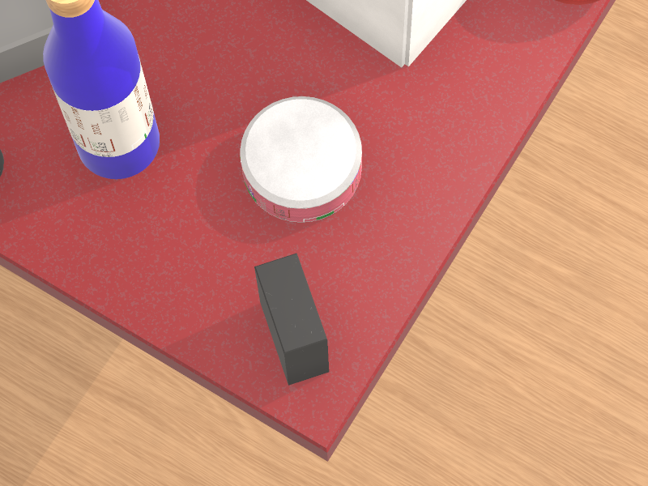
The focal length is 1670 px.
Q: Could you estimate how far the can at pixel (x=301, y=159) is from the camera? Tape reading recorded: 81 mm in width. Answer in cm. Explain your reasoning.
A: True size = 8.1 cm (given)
Edge pixels: (240, 159), (361, 159)
Apparent size = 361 - 240 = 121 px
Depth = focal length * true size / apparent size = 1670 * 8.1 / 121 = 111.8 cm
